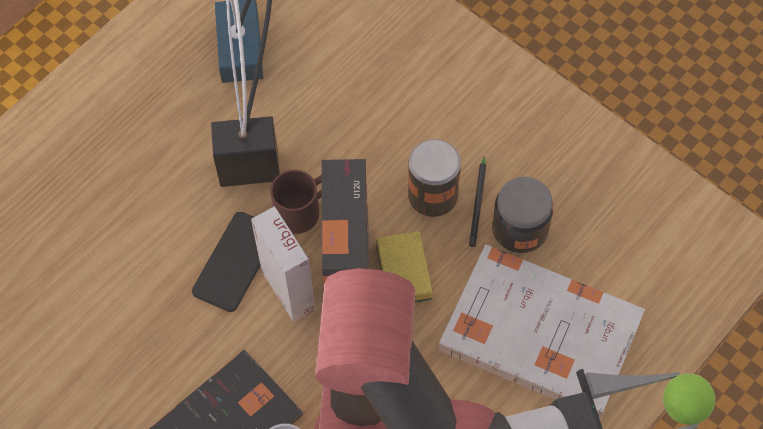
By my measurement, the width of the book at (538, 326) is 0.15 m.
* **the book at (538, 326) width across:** 0.15 m
